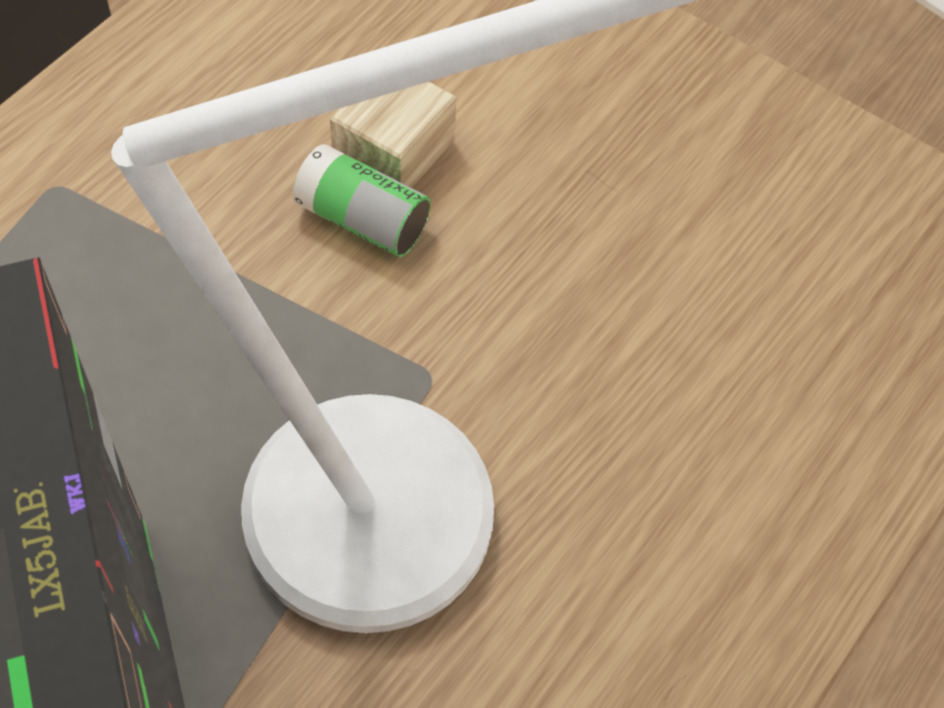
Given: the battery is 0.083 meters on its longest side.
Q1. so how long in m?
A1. 0.083 meters

